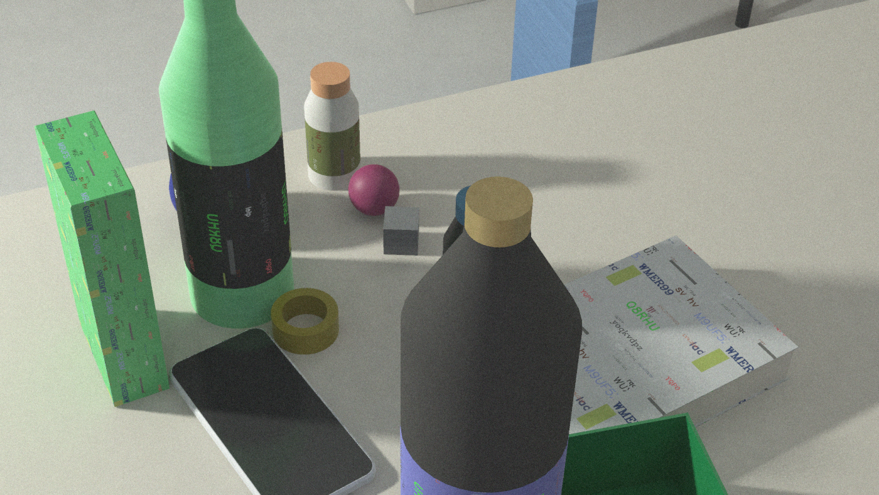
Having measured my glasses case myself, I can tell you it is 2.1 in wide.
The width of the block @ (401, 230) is 1 in.
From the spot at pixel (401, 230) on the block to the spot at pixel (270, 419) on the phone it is 7.4 in.
